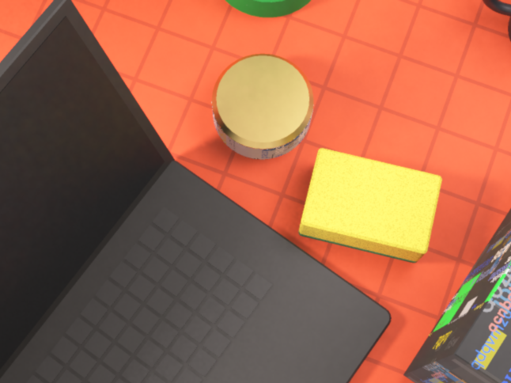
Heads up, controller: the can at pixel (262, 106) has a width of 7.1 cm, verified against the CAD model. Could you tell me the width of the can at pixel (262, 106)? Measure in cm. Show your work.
Physical size ≈ 7.1 cm (as stated)
Answer: 7.1 cm
